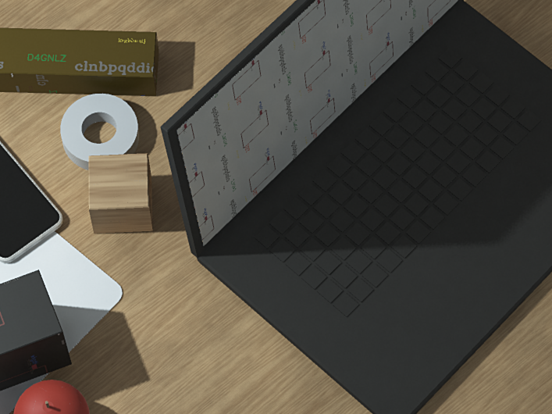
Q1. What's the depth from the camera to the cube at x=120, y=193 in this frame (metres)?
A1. Maybe 1.83 m.

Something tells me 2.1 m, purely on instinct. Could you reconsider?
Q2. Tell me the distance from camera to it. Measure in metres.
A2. Maybe 1.83 m.

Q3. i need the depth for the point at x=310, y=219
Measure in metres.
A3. Looks like 1.86 m.

